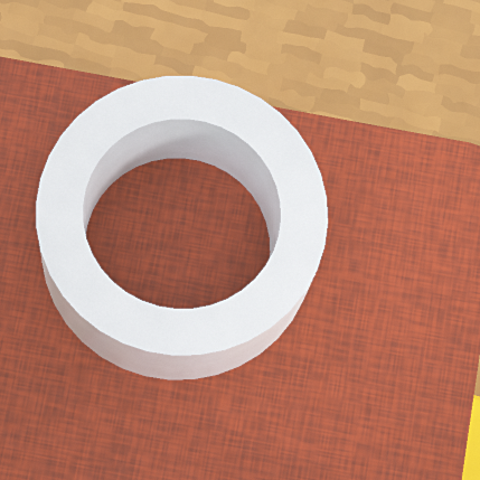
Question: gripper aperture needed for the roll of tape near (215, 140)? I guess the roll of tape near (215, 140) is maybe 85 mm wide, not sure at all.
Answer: 110 mm.

